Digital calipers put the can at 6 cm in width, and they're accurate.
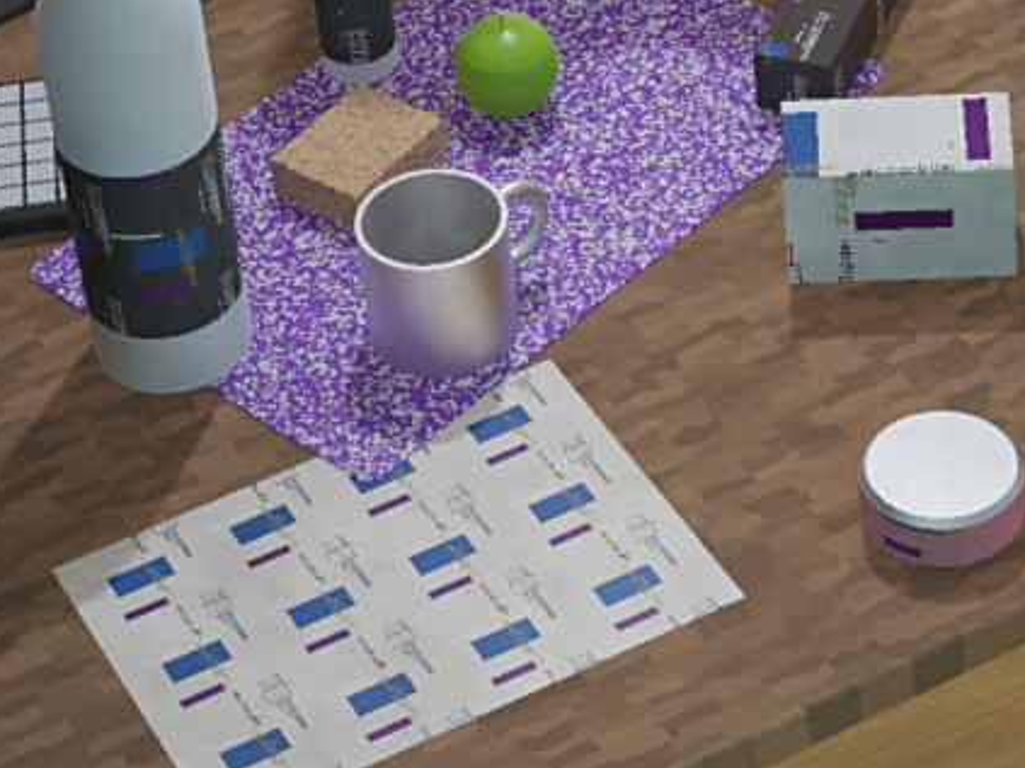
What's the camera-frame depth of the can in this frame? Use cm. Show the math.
True span ≈ 6.0 cm (from the question)
Edges: (861, 489), (1023, 489)
Span in pixels = 1023 - 861 = 162 px
Focal length ≈ 4300 px
Distance = focal length · true span / span in pixels = 4300 · 6.0 / 162 = 159.3 cm
